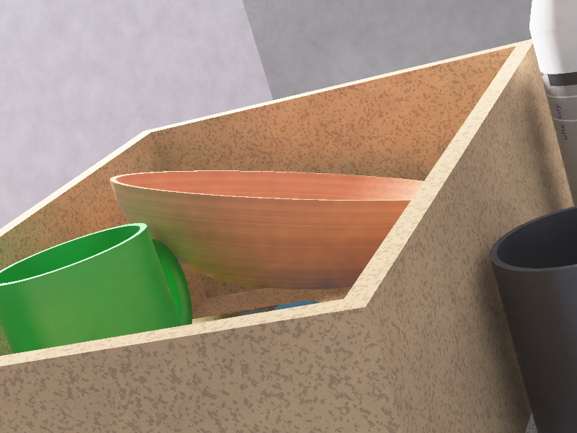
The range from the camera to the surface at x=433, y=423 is 16.8 inches.
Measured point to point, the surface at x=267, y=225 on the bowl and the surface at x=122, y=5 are 133.3 inches apart.
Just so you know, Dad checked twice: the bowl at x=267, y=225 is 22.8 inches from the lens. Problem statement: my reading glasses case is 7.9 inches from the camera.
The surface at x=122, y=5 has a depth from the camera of 152.4 inches.
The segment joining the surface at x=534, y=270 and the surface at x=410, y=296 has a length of 3 inches.
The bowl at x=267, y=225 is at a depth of 22.8 inches.
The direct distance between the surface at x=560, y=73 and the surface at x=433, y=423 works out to 10.7 inches.
